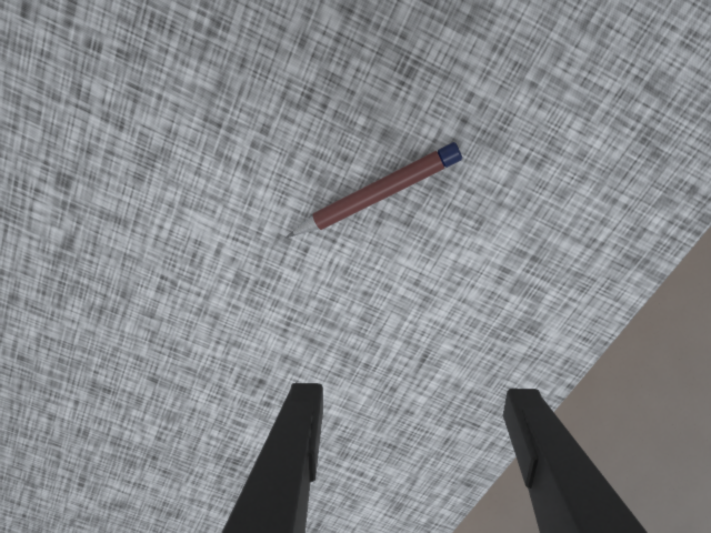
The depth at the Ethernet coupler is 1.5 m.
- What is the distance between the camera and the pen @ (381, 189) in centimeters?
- 25 centimetres
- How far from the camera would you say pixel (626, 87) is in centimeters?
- 23.4 centimetres
